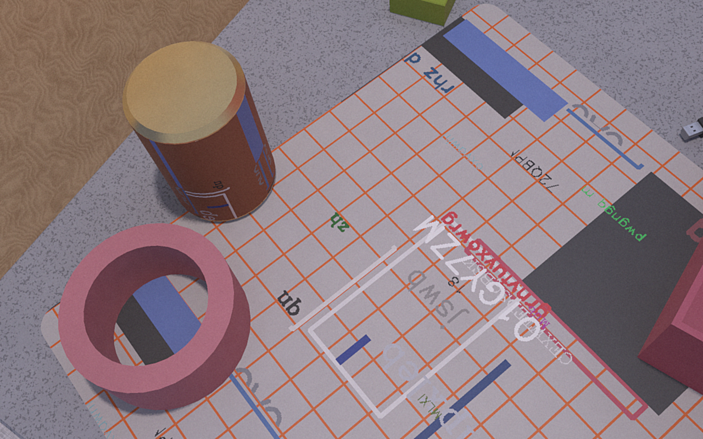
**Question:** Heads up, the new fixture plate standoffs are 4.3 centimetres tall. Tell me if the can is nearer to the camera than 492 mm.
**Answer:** Yes

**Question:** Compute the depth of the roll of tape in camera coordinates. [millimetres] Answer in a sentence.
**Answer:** The roll of tape is at a depth of 461 mm.

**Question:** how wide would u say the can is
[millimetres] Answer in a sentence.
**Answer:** Width-wise, the can comes in at 71 mm.

